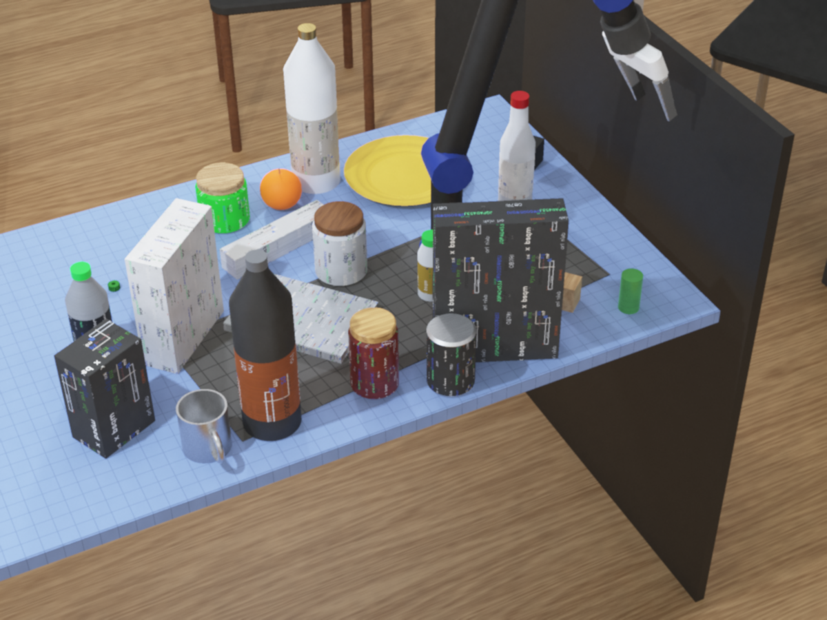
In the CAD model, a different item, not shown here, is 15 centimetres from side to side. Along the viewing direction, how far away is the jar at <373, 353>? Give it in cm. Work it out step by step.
Physical size ≈ 7.2 cm
Endpoints: (349, 353), (398, 352)
Apparent size = √((398 − 349)² + (353 − 352)²) = 49 px
Focal length ≈ 1450 px
Depth = focal length × physical size ÷ apparent size = 1450 × 7.2 ÷ 49 = 213.1 cm
